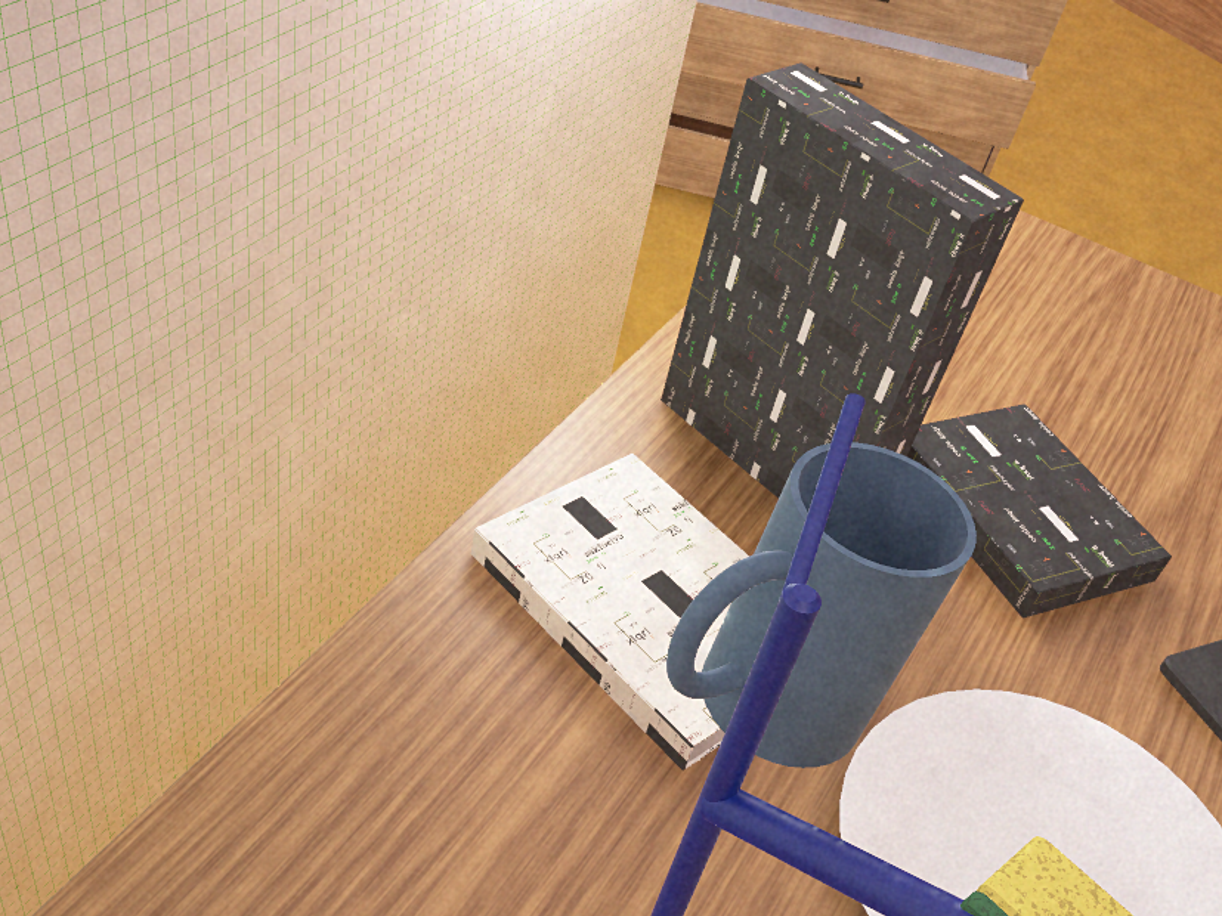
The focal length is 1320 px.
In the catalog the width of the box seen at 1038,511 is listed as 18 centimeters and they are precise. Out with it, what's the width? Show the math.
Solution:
True span = 18.0 cm (from the question)
So the width is 18.0 cm.
